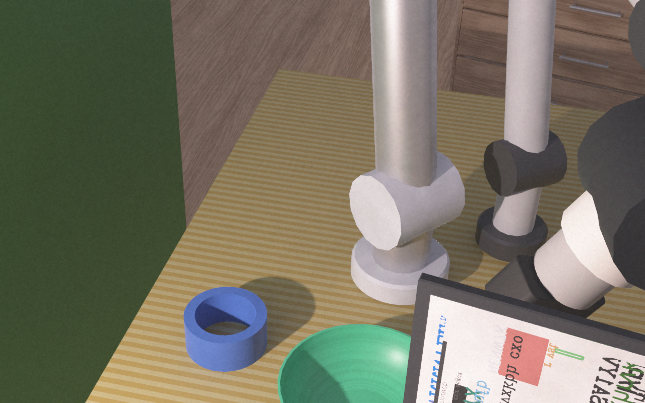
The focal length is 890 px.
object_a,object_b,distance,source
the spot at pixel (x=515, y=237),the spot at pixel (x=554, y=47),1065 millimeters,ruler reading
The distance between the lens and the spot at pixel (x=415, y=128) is 783 millimeters.
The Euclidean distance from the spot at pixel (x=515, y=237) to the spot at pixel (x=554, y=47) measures 1065 millimeters.
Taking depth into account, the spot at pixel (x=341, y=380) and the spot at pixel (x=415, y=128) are 231 millimeters apart.
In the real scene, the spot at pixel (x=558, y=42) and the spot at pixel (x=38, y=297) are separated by 1275 millimeters, point to point.
